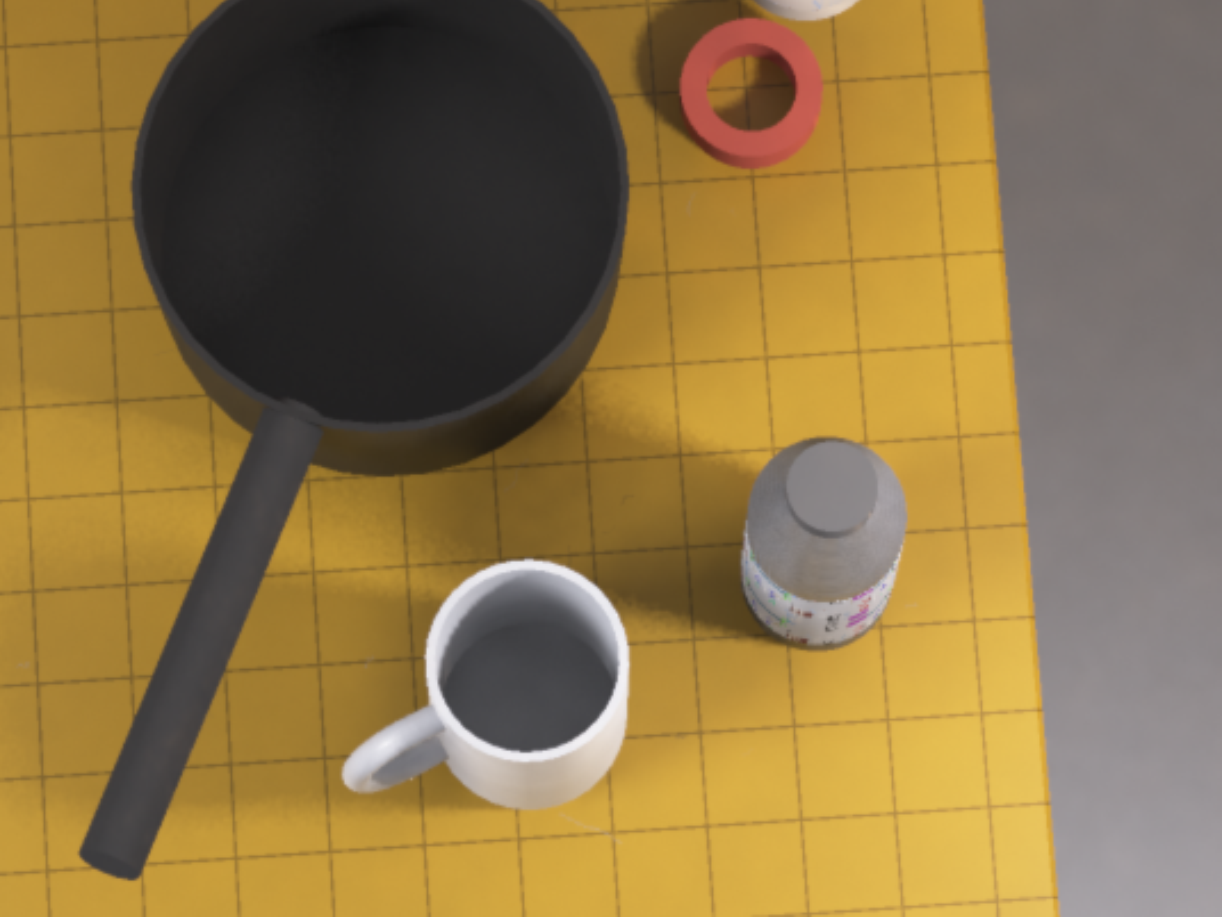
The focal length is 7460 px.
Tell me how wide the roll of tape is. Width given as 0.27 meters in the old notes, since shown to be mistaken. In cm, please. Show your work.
Distance: about 262.7 cm
Endpoints: (680, 93), (821, 93)
Apparent size = 821 - 680 = 141 px
Real size = distance * apparent size / focal length = 262.7 * 141 / 7460 = 5.0 cm
